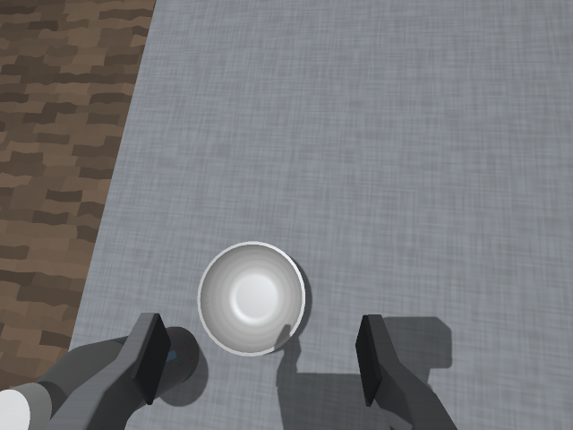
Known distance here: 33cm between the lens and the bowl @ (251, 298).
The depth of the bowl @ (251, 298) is 33cm.
